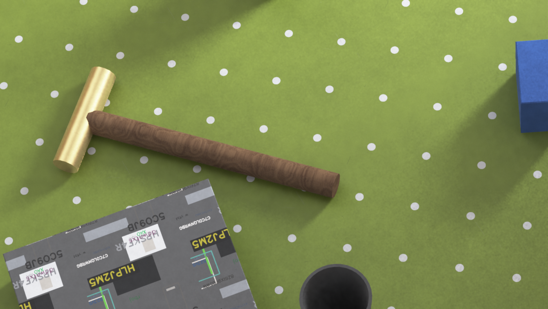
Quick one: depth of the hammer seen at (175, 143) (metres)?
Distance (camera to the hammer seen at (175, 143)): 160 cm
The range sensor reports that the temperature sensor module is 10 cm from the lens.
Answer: 1.6 metres
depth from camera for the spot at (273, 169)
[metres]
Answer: 1.58 metres
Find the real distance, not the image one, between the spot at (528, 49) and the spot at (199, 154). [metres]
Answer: 0.26 metres
